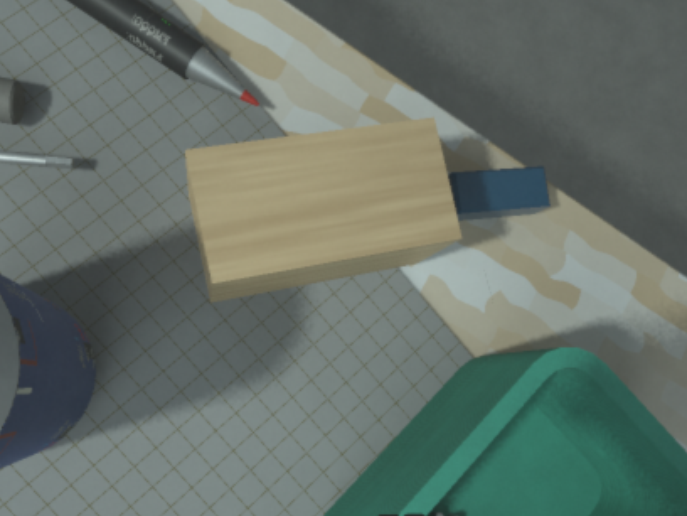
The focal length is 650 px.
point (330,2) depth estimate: 1217 mm
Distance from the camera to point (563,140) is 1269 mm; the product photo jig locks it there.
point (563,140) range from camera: 1269 mm
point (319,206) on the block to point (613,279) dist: 173 mm
